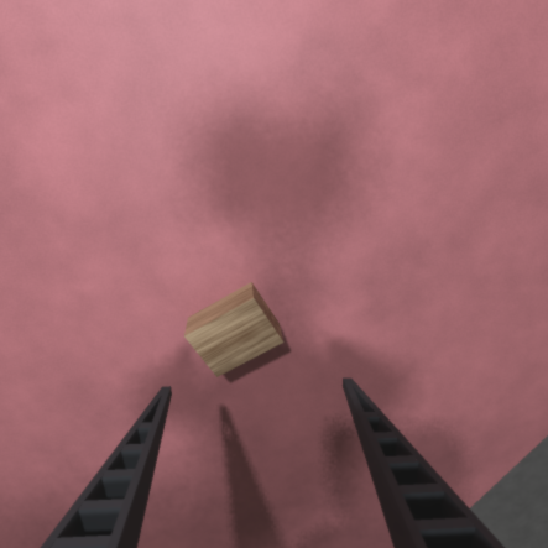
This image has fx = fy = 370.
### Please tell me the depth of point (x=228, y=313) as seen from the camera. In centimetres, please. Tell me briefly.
19.7 cm, roughly.

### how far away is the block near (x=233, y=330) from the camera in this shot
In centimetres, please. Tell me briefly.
I'd estimate 20.2 cm.

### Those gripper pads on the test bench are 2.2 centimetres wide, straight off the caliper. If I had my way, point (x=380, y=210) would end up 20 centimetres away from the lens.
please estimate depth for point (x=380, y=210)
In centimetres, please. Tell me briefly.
It's about 20.3 cm away.

